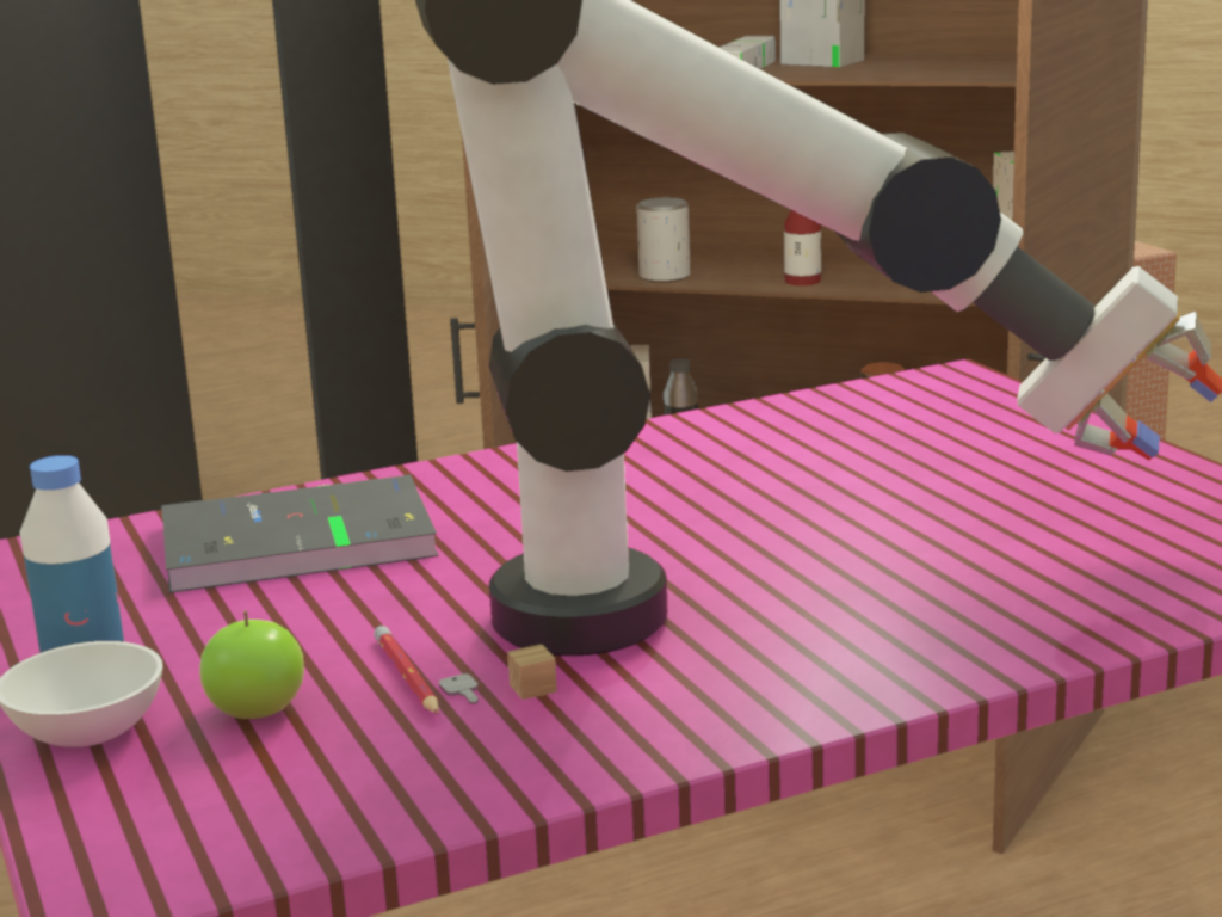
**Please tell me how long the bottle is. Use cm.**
12.5 centimetres.

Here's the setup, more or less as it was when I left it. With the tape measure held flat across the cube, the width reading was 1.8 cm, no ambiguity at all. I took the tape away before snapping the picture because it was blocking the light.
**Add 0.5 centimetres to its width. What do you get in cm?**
2.3 centimetres.

